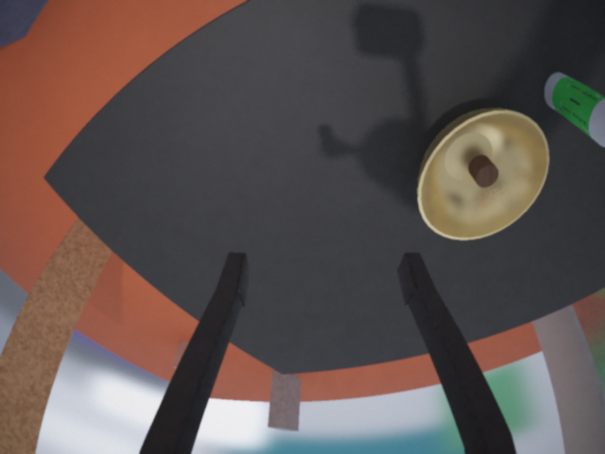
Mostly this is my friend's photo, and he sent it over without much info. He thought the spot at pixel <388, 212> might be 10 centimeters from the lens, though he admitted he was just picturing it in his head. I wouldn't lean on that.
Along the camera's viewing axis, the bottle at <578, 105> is 15 centimeters out.
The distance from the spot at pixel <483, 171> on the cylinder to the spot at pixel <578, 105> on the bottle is 14 centimeters.
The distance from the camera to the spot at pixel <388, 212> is 34 centimeters.
